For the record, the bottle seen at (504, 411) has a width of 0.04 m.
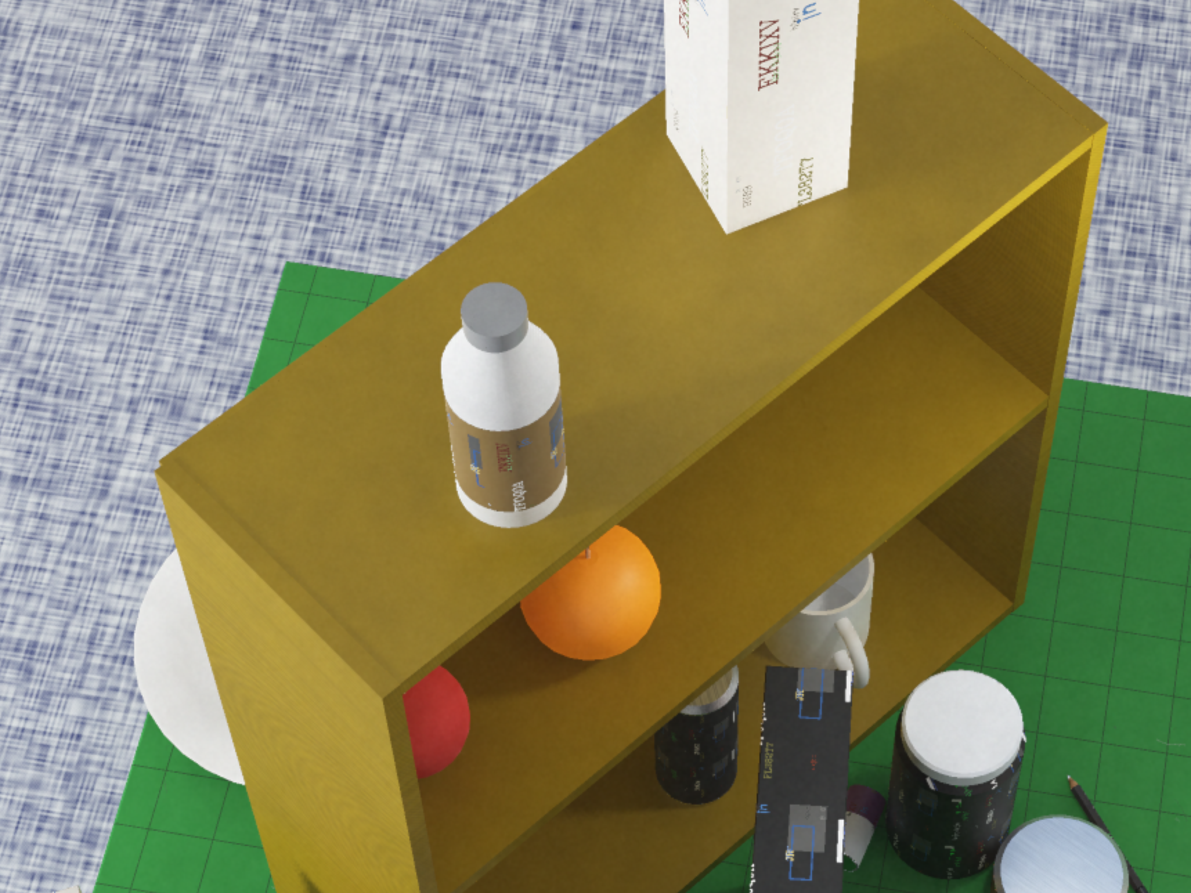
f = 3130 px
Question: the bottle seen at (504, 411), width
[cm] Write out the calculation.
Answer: Real span ≈ 4.0 cm (from the question)
No estimate is needed, so the answer is 4.0 cm.
